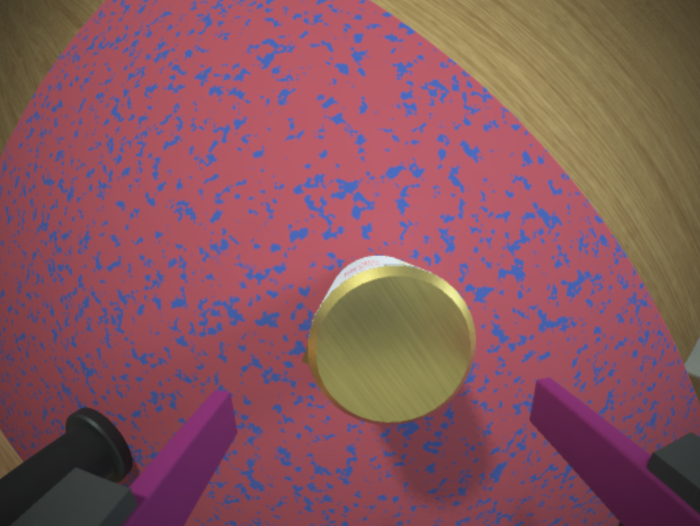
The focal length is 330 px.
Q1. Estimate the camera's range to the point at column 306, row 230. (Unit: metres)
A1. 0.241 m

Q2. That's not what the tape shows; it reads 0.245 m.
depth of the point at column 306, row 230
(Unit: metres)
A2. 0.245 m

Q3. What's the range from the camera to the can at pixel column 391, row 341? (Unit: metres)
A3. 0.135 m

